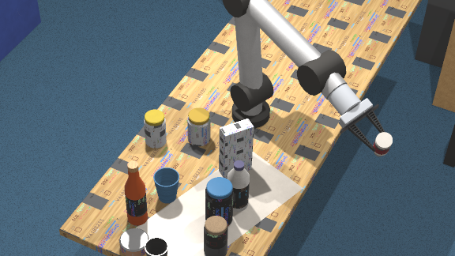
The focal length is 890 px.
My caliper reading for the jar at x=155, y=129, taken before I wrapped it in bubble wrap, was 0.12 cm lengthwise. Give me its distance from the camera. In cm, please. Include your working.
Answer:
0.12 cm can't be right, so I'll go by the picture.
Physical span ~ 12.2 cm
Endpoints: (154, 110), (156, 147)
Apparent span = sqrt((156 - 154)**2 + (147 - 110)**2) = 37 px
Depth = focal length * physical span / apparent span = 890 * 12.2 / 37 = 293.5 cm
